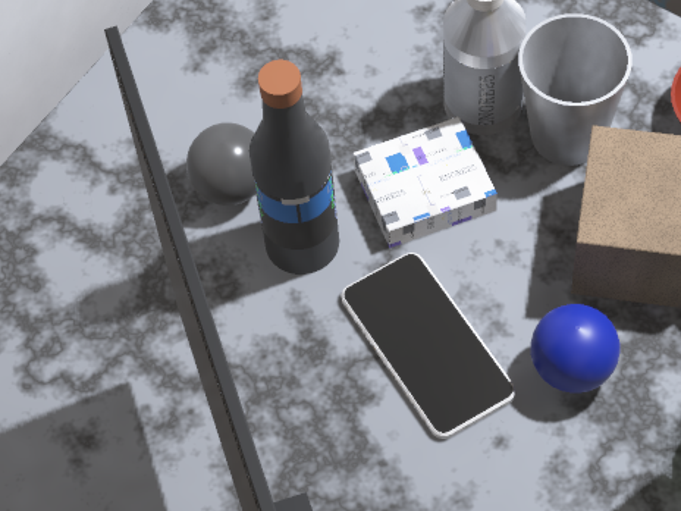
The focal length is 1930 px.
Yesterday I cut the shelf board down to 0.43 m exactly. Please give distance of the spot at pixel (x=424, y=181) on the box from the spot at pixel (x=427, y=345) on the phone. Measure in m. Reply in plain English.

The 3D distance between the spot at pixel (x=424, y=181) on the box and the spot at pixel (x=427, y=345) on the phone comes to 0.14 m.

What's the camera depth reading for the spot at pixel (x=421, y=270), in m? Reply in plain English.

The z-distance from the camera to the spot at pixel (x=421, y=270) is 1.52 m.

